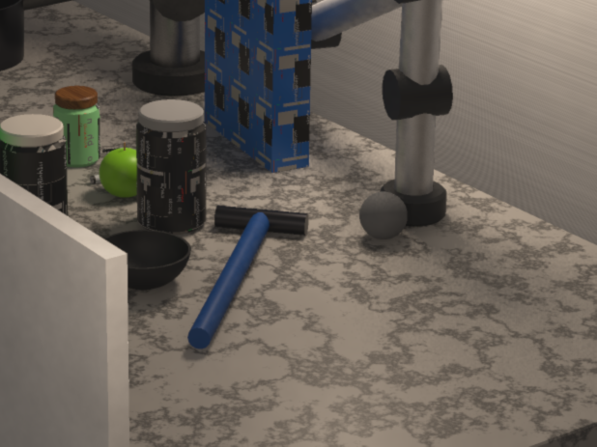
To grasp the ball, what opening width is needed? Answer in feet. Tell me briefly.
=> About 0.2 ft.
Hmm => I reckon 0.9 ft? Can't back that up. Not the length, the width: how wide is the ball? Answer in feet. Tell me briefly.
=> I'd estimate 0.2 ft.
